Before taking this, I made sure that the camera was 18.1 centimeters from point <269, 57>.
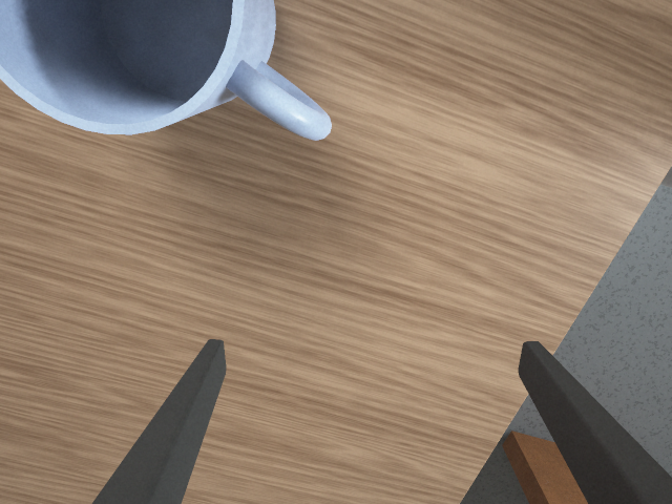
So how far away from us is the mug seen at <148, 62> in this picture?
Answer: around 17.8 centimeters
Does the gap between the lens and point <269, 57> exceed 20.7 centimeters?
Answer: no
